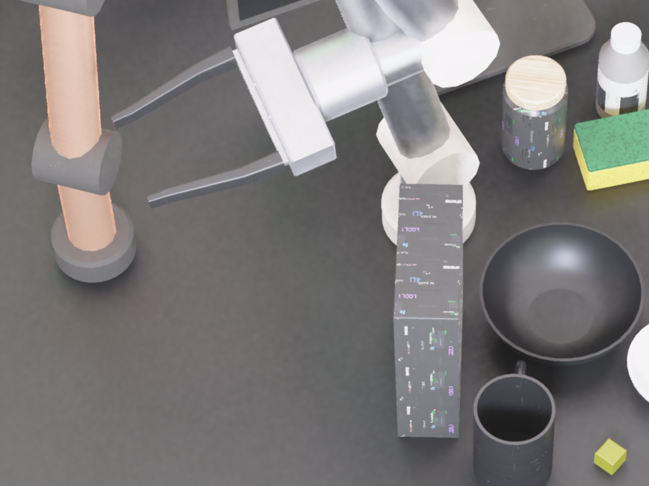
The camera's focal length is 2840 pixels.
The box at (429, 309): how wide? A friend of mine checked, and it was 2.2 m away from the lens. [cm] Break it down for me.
Distance = 220.0 cm, as given
Edge pixels: (393, 309), (462, 311)
Apparent size = √((462 - 393)² + (311 - 309)²) = 69 px
Physical size = distance · apparent size / focal length = 220.0 · 69 / 2840 = 5.3 cm
